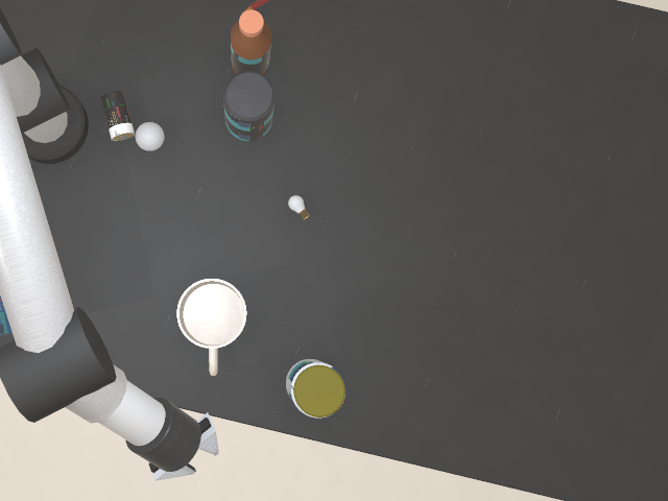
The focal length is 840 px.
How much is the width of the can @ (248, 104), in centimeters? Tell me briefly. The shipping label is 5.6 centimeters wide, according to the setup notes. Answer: About 6.2 cm.
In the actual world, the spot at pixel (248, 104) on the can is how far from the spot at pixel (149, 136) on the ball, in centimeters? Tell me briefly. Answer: My estimate is 15.9 cm.
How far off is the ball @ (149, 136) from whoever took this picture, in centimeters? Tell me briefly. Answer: Around 114.1 cm.
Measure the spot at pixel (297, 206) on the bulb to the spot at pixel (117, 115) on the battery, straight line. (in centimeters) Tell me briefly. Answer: Roughly 27.6 cm.
